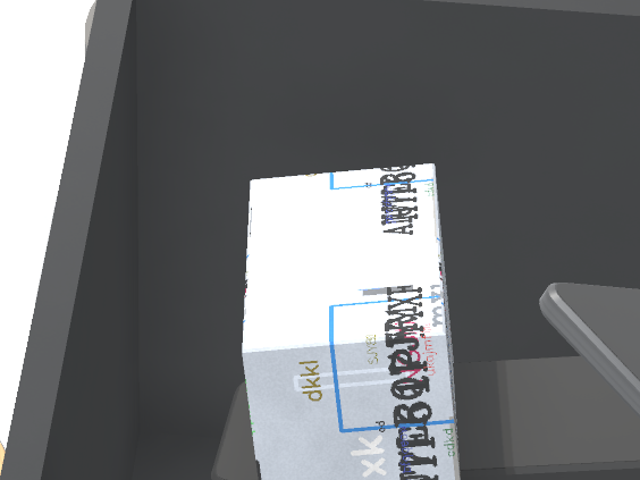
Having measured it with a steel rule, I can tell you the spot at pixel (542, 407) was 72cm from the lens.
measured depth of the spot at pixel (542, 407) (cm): 72
